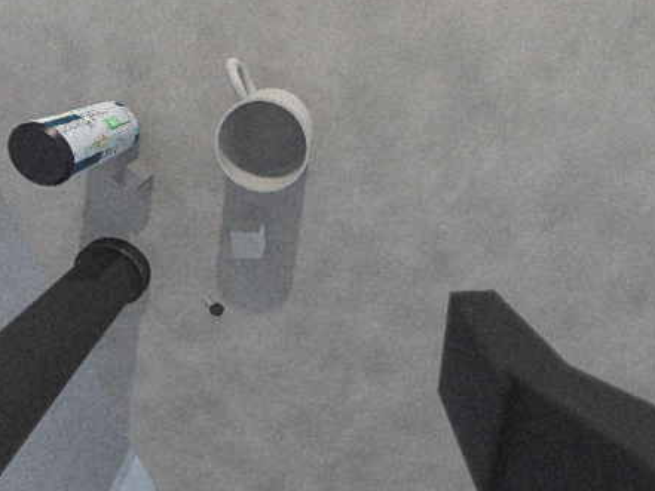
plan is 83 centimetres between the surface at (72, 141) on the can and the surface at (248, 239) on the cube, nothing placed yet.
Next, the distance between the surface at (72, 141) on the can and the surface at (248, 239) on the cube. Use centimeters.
Just about 19.9 centimetres.
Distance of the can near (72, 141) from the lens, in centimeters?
It's 31.1 centimetres away.
